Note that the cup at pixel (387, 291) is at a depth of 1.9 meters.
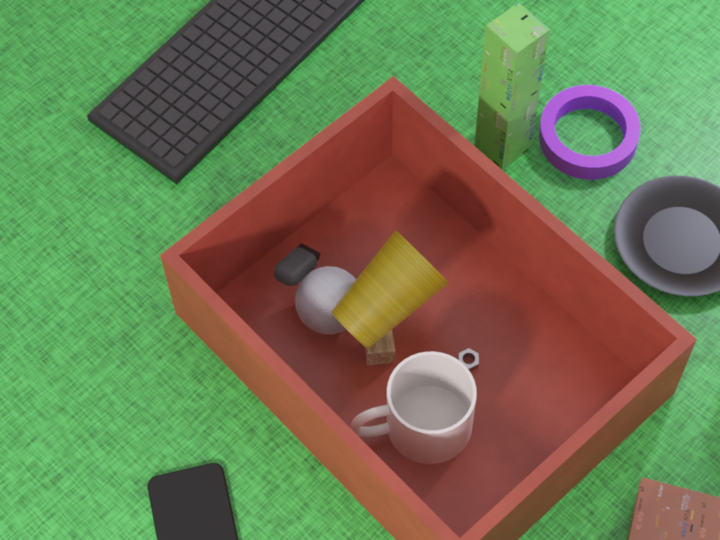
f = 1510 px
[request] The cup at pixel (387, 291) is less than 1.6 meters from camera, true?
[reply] No.
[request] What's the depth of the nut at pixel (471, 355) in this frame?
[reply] 2.01 meters.
